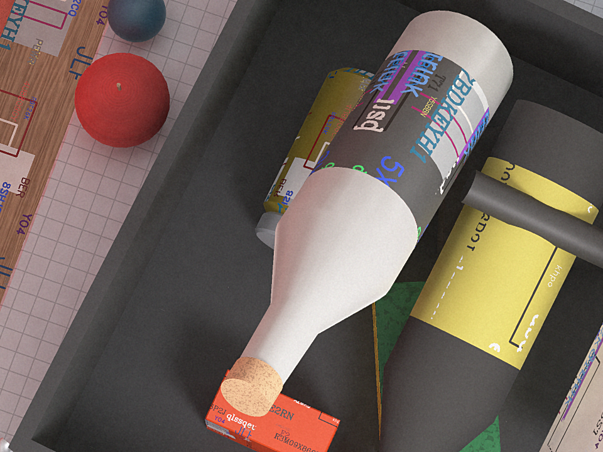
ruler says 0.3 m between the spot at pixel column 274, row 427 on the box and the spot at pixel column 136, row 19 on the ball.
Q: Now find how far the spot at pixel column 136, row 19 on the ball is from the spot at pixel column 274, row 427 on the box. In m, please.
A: 0.3
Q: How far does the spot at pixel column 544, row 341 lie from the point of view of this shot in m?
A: 1.46
